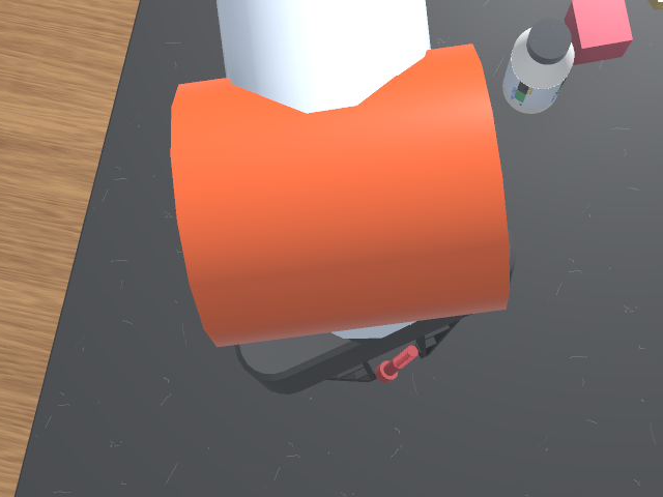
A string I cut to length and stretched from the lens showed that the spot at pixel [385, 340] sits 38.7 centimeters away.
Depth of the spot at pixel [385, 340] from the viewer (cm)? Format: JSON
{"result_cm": 38.7}
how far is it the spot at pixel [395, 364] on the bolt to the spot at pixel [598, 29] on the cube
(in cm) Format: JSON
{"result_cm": 30.9}
